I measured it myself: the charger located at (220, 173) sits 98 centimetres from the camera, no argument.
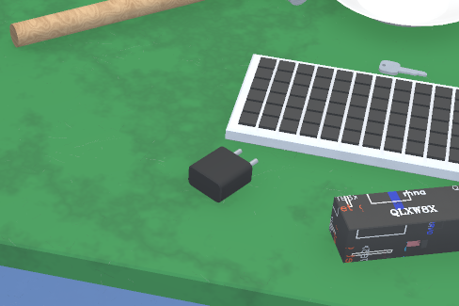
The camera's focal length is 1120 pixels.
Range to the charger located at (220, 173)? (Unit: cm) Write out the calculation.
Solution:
Depth = 98.0 cm (as stated)
Answer: 98.0 cm
